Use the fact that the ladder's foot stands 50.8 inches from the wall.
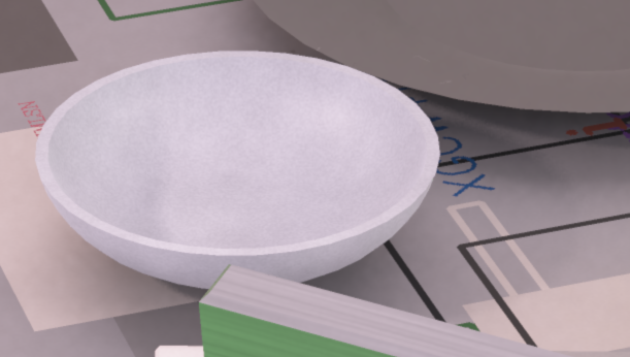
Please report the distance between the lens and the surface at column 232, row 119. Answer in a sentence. In camera coordinates, the surface at column 232, row 119 has a depth of 36.4 inches.
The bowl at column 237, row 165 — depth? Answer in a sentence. Along the camera's viewing axis, the bowl at column 237, row 165 is 36.1 inches out.
